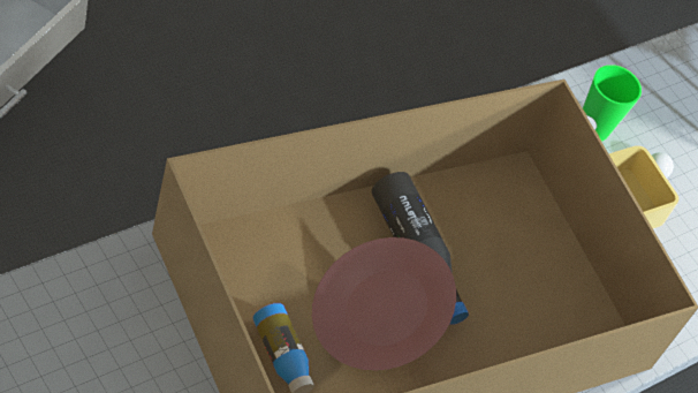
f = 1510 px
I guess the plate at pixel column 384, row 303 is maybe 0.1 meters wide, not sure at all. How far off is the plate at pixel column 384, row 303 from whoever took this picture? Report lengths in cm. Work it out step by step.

Physical size ~ 19.6 cm
Endpoints: (312, 303), (454, 303)
Size in pixels = 454 - 312 = 142 px
Depth = focal length * physical size / size in pixels = 1510 * 19.6 / 142 = 208.4 cm
